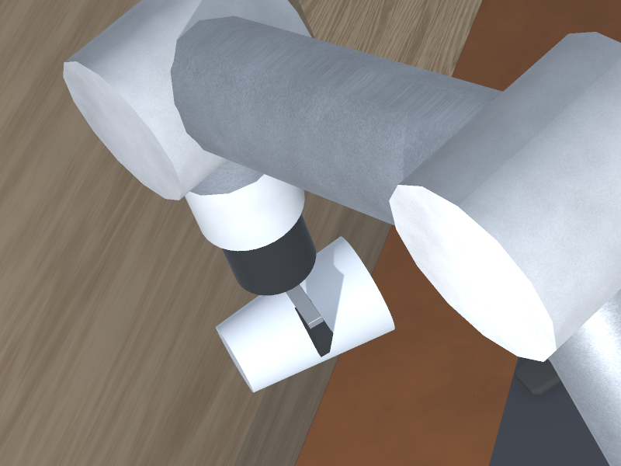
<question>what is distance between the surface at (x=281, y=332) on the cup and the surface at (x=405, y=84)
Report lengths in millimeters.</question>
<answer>around 420 millimetres</answer>
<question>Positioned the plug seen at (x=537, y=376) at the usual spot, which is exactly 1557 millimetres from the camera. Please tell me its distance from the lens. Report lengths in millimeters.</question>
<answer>1557 millimetres</answer>
